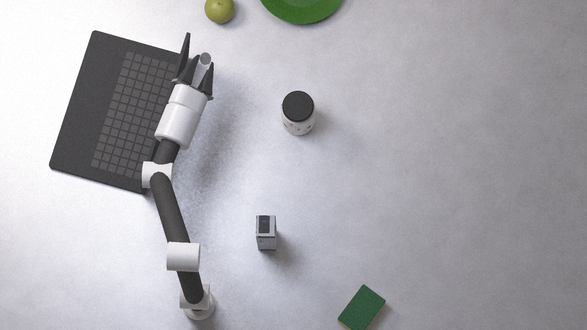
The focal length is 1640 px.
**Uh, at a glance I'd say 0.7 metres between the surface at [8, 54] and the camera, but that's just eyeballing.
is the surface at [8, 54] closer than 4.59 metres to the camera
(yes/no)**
yes

